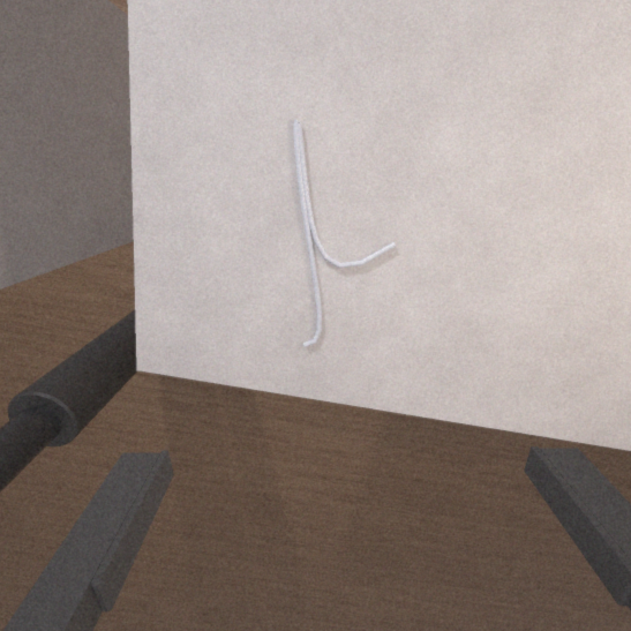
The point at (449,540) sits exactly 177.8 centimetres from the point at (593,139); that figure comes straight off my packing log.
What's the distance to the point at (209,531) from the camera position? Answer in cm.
Seen from the camera, the point at (209,531) lies at a depth of 159.7 centimetres.
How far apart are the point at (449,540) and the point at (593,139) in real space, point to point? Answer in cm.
Measured in 3D, the distance from the point at (449,540) to the point at (593,139) is 177.8 centimetres.
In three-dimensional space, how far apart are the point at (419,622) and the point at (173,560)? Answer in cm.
The point at (419,622) and the point at (173,560) are 133.5 centimetres apart.
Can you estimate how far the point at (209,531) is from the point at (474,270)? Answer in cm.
A straight line from the point at (474,270) to the point at (209,531) would be 174.3 centimetres long.
